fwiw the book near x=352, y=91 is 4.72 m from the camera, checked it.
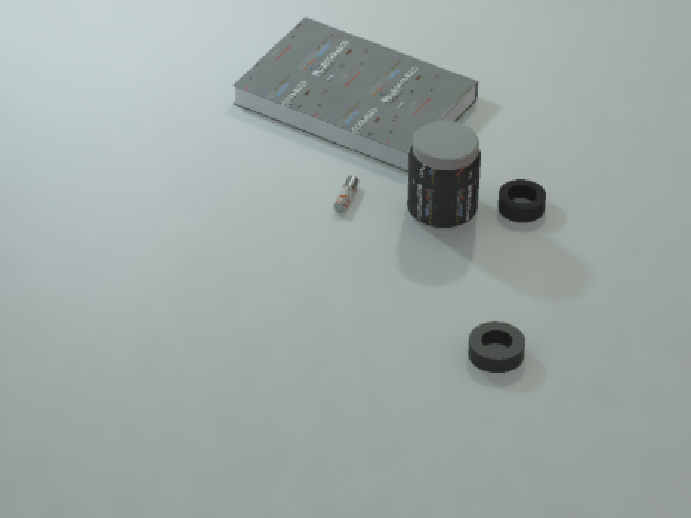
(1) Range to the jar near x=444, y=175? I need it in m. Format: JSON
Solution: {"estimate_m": 4.46}
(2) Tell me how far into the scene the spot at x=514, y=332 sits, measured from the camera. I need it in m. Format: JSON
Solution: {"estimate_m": 4.32}
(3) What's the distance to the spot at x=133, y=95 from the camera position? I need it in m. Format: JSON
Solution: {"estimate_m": 4.76}
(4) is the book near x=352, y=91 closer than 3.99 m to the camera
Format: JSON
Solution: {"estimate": false}
